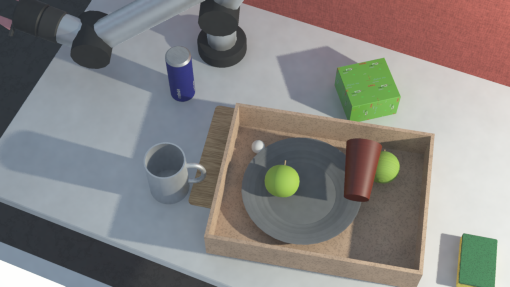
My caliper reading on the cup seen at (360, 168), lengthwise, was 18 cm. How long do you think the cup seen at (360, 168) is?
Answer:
18 cm
